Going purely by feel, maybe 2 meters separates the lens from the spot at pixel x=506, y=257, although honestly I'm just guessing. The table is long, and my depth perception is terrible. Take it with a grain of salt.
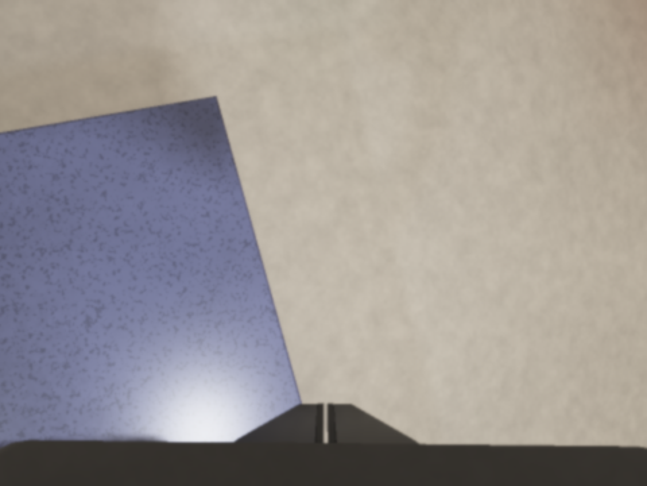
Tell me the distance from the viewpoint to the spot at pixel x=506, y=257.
1.52 meters.
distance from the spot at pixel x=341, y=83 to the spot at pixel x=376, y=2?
0.29 meters.
